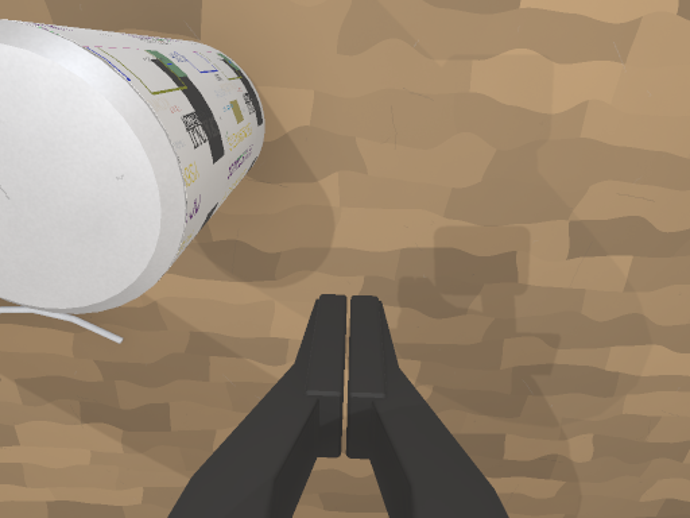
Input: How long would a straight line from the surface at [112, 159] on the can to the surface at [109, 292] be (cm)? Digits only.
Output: 3.2
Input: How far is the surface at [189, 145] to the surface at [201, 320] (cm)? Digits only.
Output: 16.7
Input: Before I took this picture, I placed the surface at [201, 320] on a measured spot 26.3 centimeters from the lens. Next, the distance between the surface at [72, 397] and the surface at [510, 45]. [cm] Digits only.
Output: 33.2
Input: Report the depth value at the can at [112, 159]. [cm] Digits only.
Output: 9.5
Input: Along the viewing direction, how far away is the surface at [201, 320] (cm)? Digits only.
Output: 26.3
